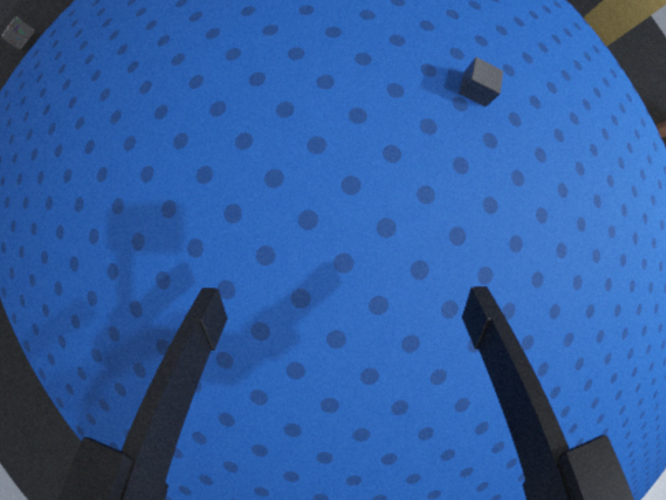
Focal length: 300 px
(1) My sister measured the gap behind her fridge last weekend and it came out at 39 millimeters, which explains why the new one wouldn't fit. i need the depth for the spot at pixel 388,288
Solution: 216 millimeters.
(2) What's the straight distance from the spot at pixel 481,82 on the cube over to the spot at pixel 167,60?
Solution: 283 millimeters.
